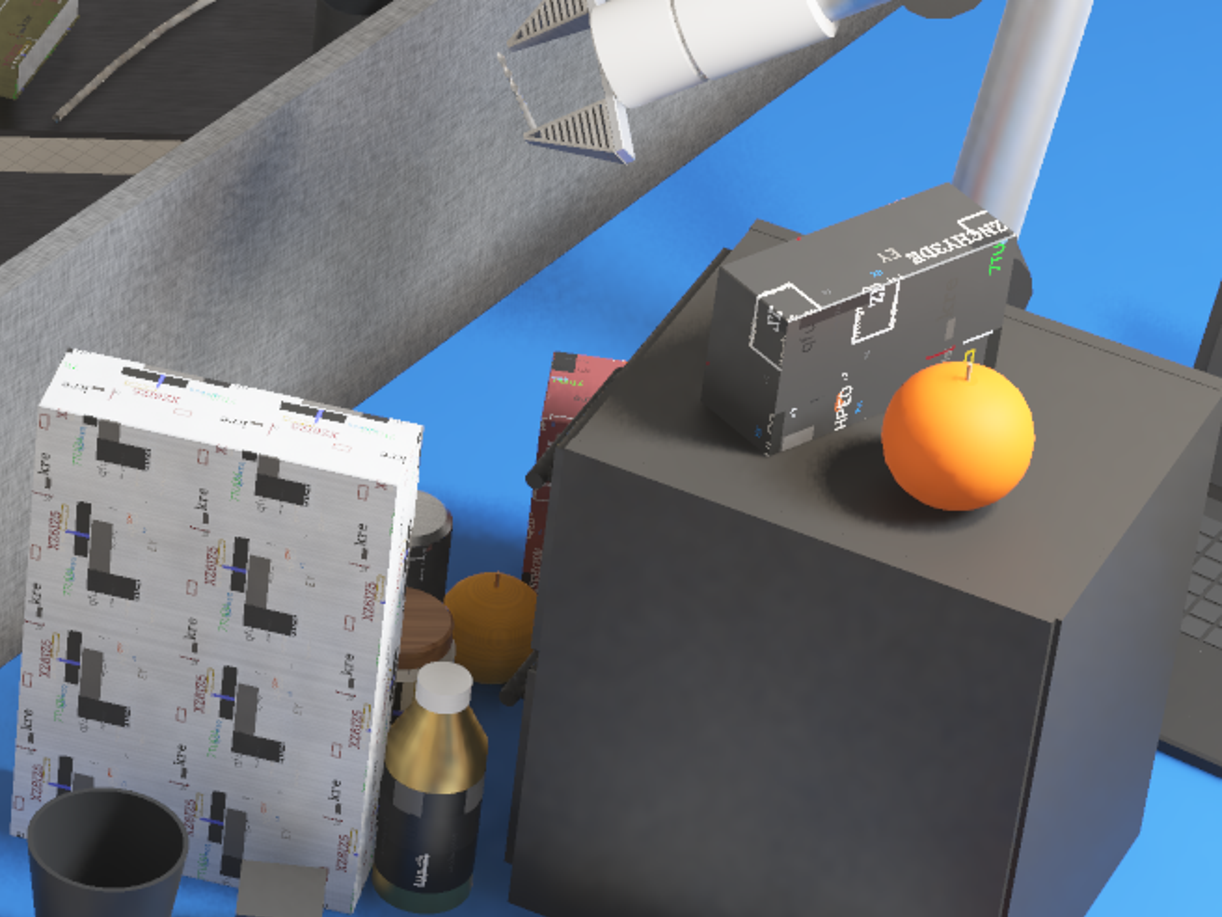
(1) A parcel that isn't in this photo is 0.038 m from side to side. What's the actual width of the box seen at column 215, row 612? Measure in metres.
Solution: 0.21 m
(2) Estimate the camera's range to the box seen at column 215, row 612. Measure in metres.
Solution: 3.75 m
